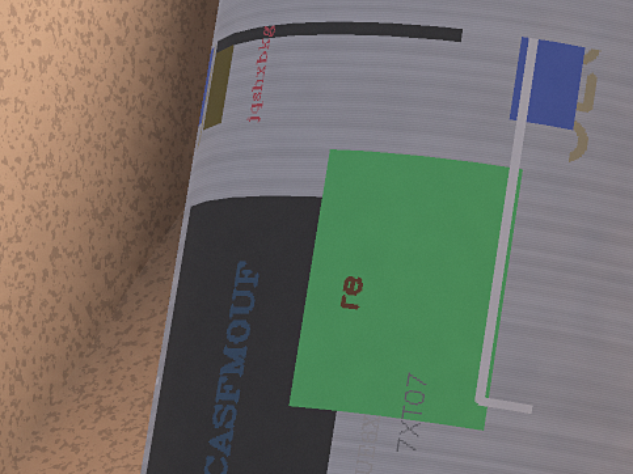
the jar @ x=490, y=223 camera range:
0.382 meters
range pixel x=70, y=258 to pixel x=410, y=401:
0.206 meters
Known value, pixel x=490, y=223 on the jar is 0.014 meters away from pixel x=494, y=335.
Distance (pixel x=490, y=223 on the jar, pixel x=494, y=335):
0.014 meters
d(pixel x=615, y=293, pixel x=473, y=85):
0.031 meters
